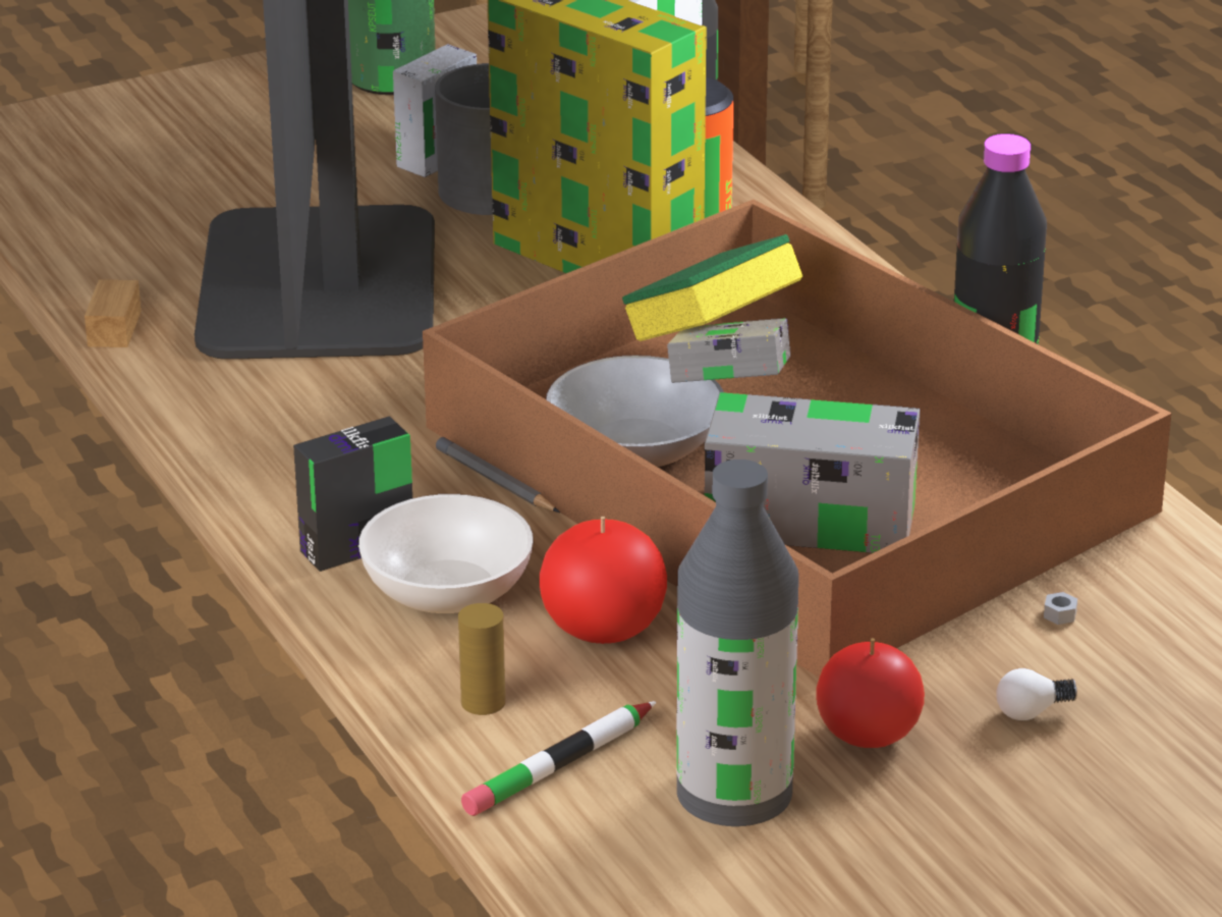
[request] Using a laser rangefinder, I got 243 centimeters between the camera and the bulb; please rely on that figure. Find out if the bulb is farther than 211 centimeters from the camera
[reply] yes
